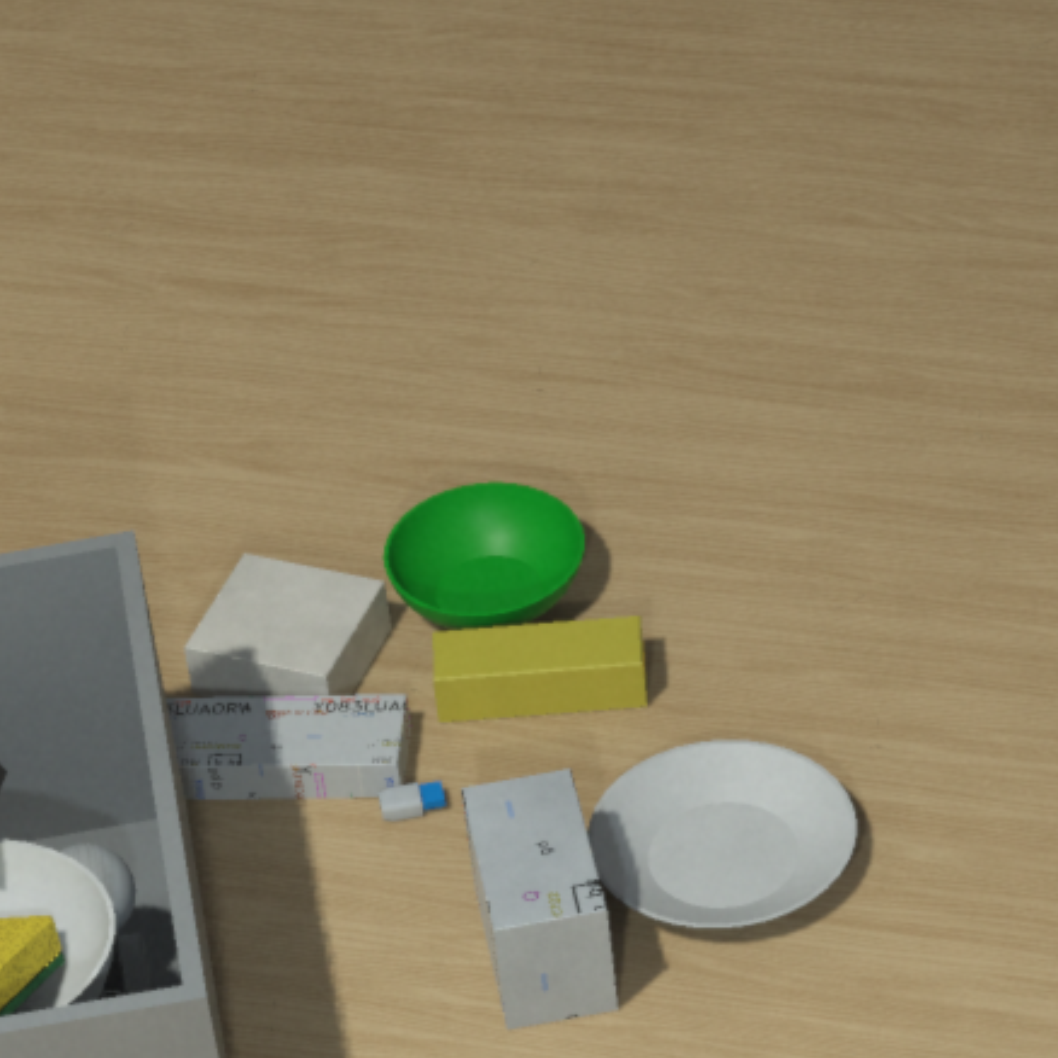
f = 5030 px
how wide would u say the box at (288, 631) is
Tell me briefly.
Probably around 0.11 m.
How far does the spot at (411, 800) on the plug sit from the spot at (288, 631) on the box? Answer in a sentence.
That's roughly 0.15 m.
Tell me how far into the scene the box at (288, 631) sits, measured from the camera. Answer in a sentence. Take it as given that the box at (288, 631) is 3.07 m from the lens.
The camera is 3.07 m from the box at (288, 631).
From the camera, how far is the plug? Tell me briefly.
2.99 m.
